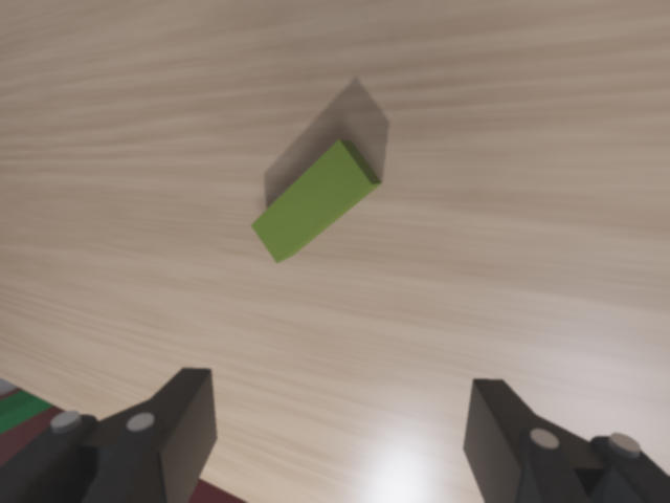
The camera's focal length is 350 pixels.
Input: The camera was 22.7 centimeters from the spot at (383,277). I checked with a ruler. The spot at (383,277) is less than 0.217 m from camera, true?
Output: No
